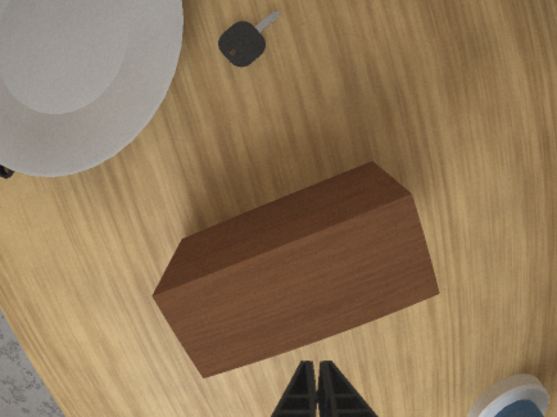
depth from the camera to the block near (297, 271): Approx. 0.212m
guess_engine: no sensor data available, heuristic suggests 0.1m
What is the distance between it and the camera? Approx. 0.212m
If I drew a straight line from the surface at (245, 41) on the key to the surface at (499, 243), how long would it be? Approx. 0.24m
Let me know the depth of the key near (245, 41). Approx. 0.254m
